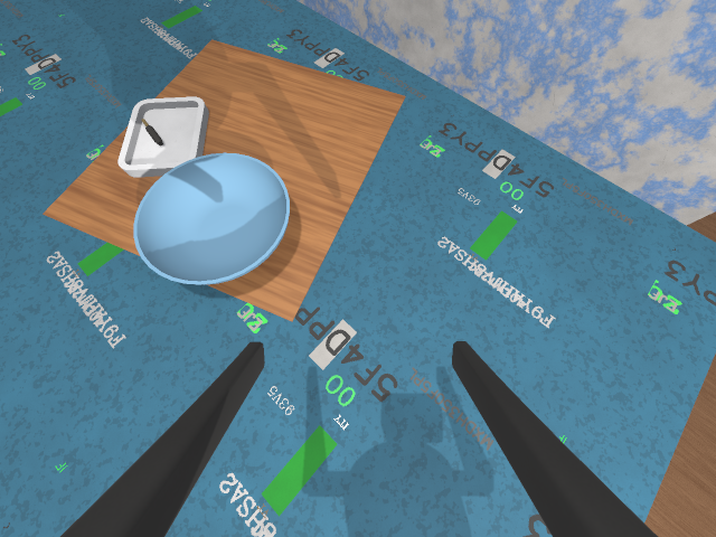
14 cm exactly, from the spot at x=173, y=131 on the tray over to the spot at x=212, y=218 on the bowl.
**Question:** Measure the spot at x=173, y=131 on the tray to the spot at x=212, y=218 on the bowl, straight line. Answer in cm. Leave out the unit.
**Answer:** 14

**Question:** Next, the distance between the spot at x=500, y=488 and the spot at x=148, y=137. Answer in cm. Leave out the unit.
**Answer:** 49.7

